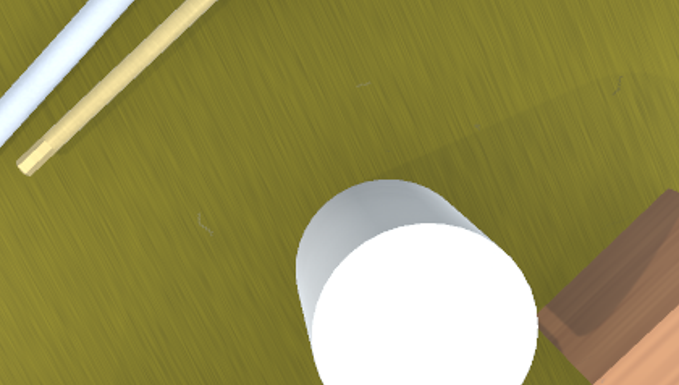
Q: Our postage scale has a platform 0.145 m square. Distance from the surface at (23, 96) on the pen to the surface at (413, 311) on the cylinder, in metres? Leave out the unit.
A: 0.114
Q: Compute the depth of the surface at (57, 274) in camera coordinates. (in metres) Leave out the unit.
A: 0.276
